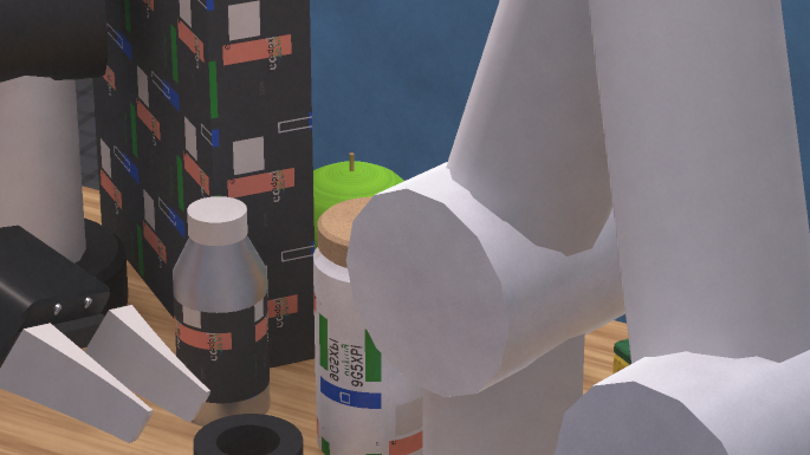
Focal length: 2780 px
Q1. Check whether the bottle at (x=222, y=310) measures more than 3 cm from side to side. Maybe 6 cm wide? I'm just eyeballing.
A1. Yes

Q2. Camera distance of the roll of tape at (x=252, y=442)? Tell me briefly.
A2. Approximately 140 cm.

